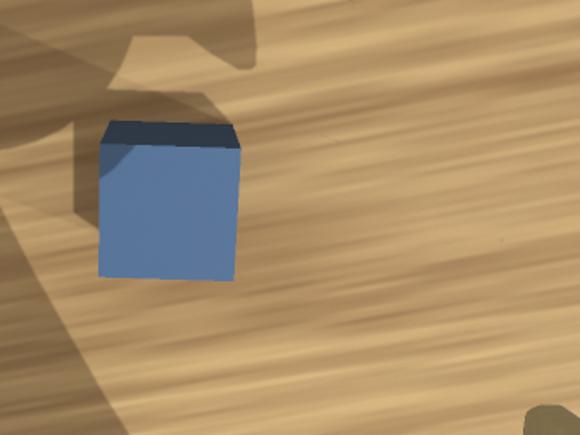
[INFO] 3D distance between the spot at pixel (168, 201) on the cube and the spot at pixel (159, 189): 4 millimetres.
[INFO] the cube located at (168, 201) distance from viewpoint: 226 millimetres.
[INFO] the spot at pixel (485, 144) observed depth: 272 millimetres.
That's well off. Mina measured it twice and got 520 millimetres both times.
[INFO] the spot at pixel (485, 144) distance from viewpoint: 520 millimetres.
